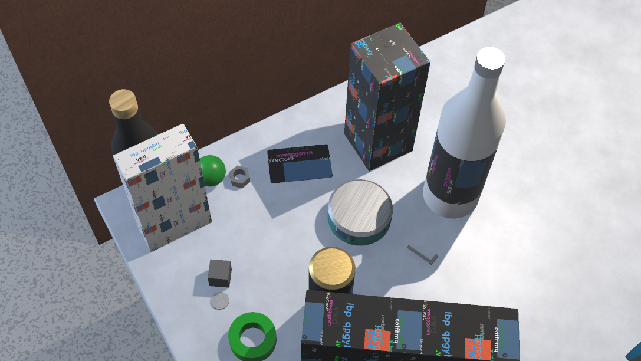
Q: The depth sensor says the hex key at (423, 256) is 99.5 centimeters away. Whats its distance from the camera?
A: 99.5 centimeters.
